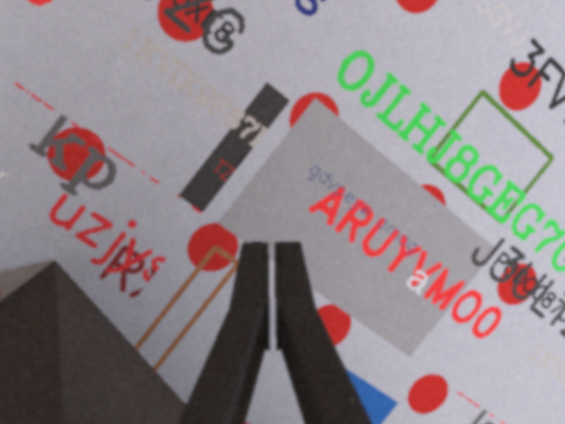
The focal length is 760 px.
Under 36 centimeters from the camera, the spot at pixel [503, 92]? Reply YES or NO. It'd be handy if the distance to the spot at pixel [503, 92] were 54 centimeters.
YES
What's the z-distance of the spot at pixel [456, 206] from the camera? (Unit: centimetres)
It's roughly 27 centimeters from the lens.
